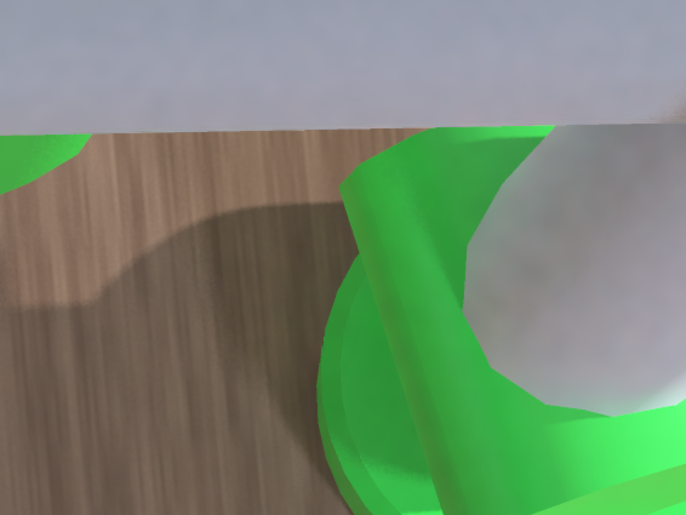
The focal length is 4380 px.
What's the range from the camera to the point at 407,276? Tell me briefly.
The z-distance from the camera to the point at 407,276 is 86.3 cm.
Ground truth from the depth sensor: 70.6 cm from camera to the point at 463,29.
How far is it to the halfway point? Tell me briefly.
Going by the figure you gave, it's 35.3 cm.
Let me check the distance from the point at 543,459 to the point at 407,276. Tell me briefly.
A string stretched from the point at 543,459 to the point at 407,276 would measure 4.8 cm.
